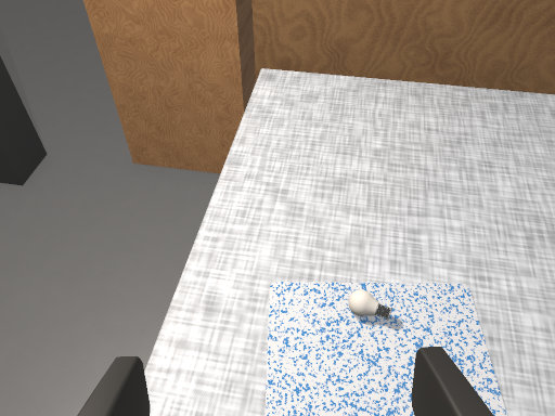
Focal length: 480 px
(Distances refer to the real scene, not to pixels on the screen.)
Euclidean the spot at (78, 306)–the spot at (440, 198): 52.2 inches
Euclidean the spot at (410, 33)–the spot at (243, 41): 37.9 inches
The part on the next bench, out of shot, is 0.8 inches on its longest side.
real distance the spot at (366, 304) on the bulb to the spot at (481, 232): 7.5 inches
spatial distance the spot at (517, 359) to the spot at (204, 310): 12.1 inches
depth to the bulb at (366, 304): 18.4 inches
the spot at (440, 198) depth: 23.5 inches
